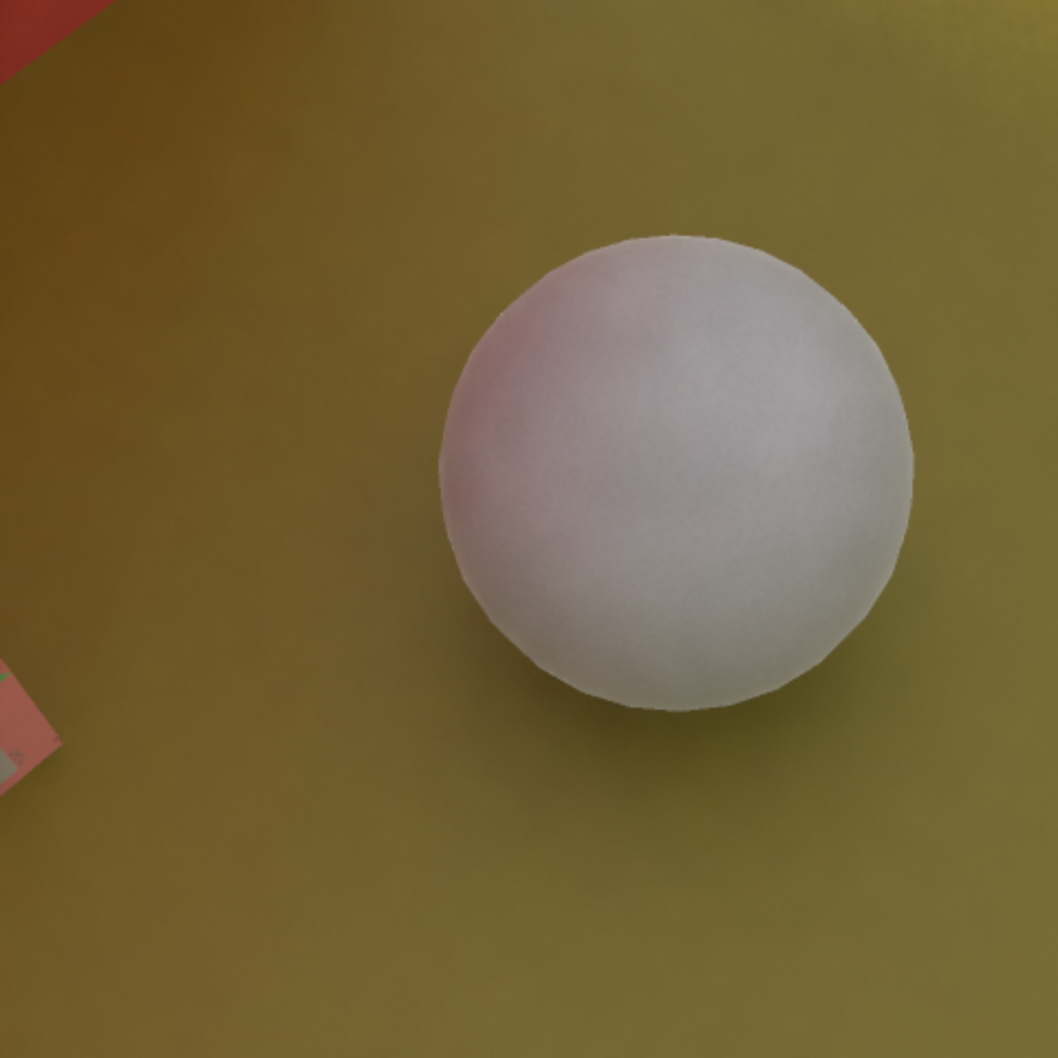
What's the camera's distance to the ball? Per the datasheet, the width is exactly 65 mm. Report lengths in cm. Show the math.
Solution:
Real span ≈ 6.5 cm (your figure)
Edge pixels: (509, 305), (841, 637)
Span in pixels = √((841 - 509)² + (637 - 305)²) = 470 px
Focal length ≈ 2090 px
Distance = focal length · real span / span in pixels = 2090 · 6.5 / 470 = 28.9 cm
